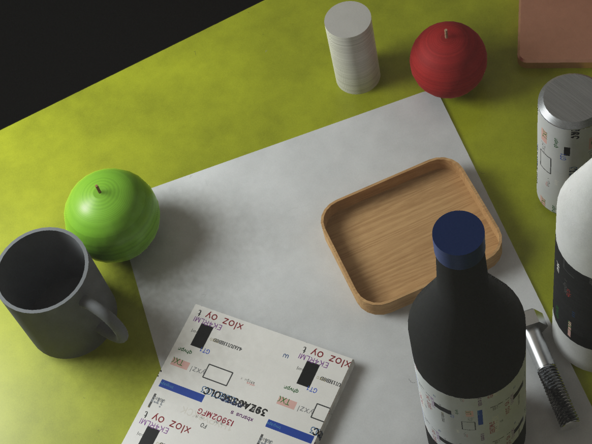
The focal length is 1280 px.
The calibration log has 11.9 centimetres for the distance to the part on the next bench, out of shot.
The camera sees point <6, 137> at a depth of 120.7 centimetres.
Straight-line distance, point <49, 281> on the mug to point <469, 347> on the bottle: 44.7 centimetres.
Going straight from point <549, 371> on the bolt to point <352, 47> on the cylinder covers 33.2 centimetres.
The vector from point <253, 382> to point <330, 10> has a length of 33.5 centimetres.
